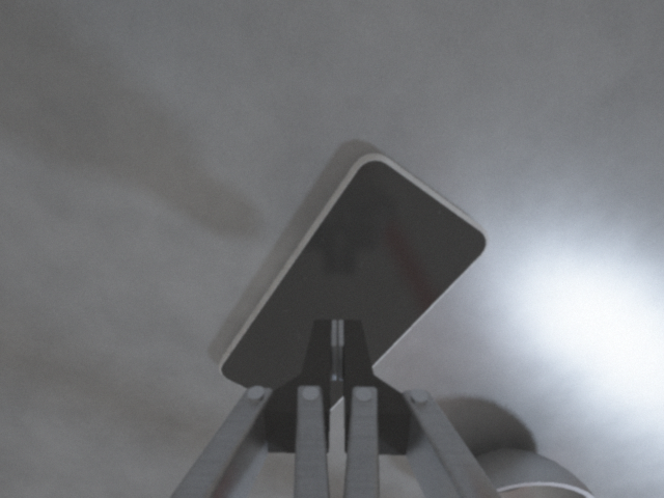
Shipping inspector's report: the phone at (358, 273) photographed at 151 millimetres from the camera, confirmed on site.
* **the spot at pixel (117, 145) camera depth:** 138 millimetres
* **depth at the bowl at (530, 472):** 177 millimetres
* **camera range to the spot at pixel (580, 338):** 173 millimetres
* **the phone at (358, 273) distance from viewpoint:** 151 millimetres
